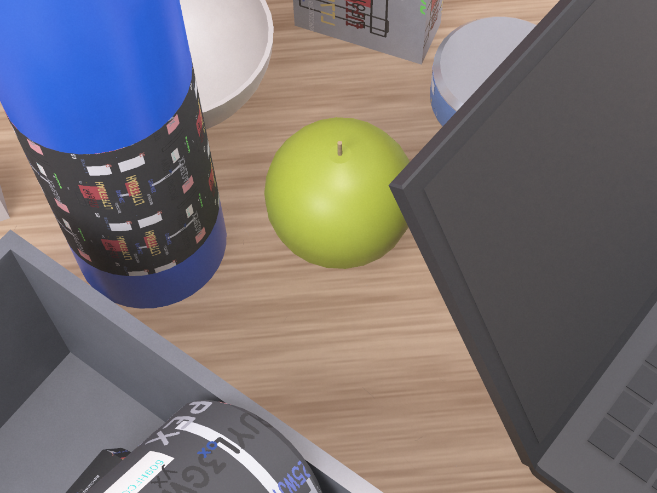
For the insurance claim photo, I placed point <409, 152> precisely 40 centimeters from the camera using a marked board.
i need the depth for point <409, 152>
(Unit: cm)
40 centimeters

